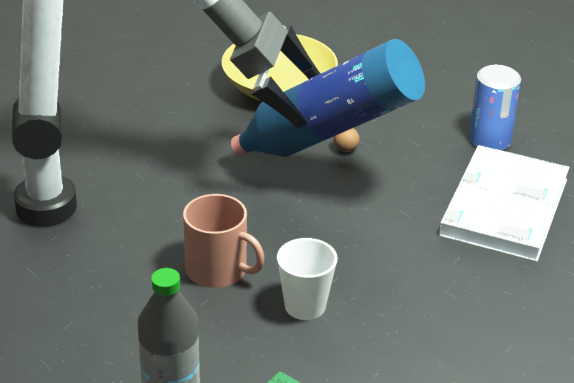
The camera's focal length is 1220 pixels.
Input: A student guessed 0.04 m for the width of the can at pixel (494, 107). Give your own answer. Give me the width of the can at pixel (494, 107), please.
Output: 0.06 m
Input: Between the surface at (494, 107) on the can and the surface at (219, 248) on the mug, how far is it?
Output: 0.51 m
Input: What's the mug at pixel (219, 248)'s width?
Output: 0.09 m
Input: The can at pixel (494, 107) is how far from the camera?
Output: 1.83 m
